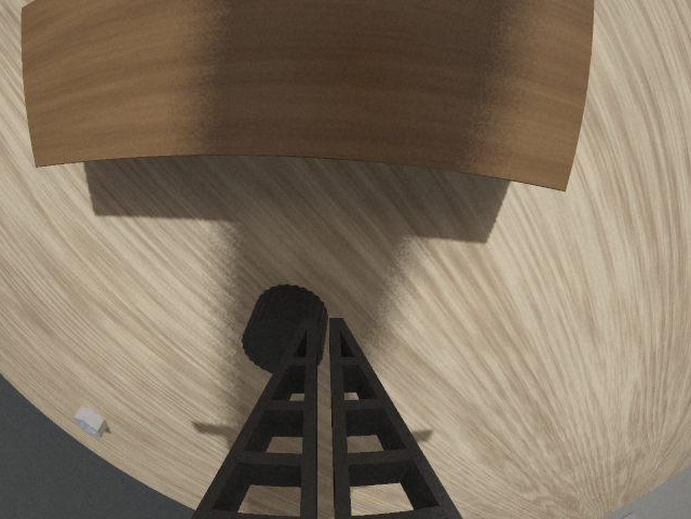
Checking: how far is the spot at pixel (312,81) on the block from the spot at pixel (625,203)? 11.9 cm
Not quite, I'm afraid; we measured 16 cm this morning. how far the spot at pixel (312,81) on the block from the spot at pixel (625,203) 16 cm
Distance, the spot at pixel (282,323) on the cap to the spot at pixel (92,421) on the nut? 31.2 cm
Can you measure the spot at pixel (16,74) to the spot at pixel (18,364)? 35.5 cm
